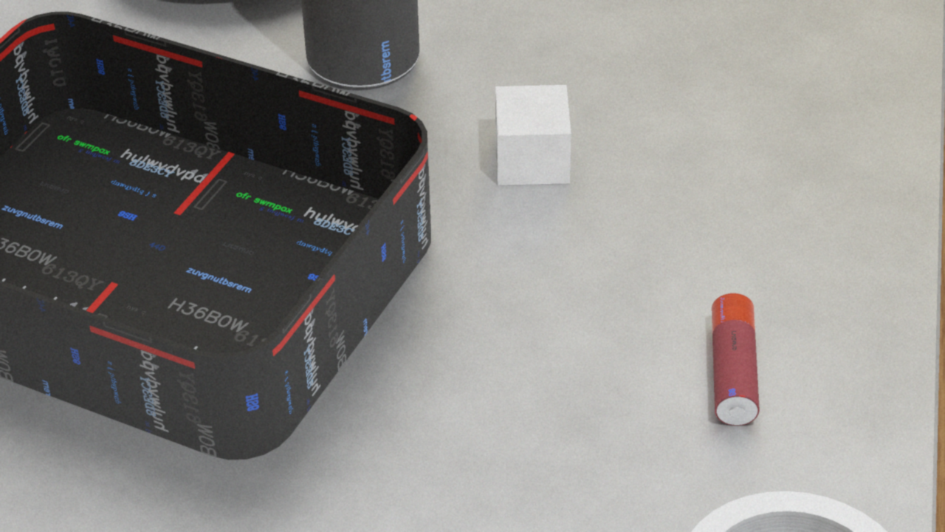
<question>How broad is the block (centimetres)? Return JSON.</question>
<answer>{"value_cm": 3.9}</answer>
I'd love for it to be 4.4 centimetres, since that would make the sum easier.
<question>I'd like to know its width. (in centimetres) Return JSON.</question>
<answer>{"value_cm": 3.9}</answer>
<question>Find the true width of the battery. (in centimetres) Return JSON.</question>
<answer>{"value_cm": 2}</answer>
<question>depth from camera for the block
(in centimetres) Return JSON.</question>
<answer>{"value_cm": 105.6}</answer>
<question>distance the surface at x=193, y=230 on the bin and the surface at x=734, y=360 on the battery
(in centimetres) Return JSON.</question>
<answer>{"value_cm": 29.6}</answer>
